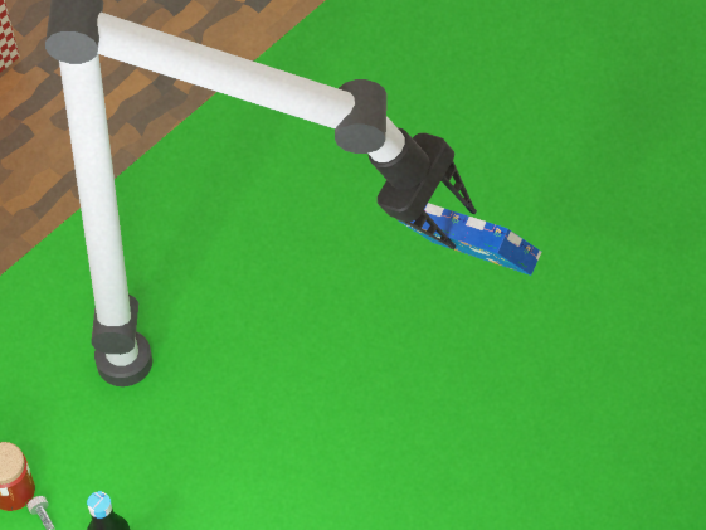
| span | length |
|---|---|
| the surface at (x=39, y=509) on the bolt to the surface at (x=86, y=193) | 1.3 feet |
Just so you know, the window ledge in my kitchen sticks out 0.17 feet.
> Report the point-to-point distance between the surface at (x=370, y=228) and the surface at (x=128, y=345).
1.1 feet.
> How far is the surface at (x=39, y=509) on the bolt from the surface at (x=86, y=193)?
1.3 feet.
